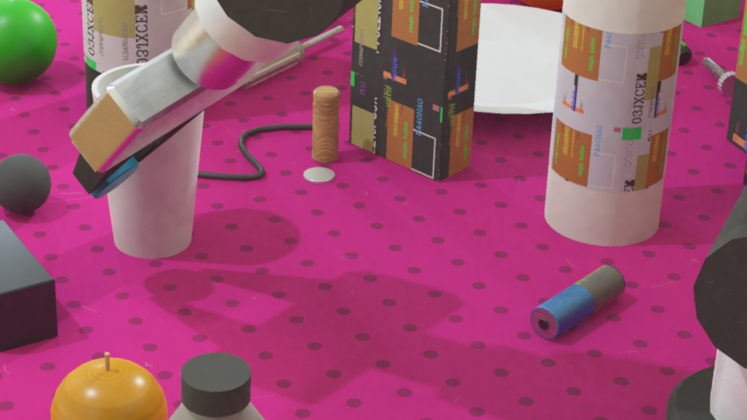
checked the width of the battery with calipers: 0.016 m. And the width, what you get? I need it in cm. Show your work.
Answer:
True size ≈ 1.6 cm (given)
There's nothing to calculate: the width is 1.6 cm.
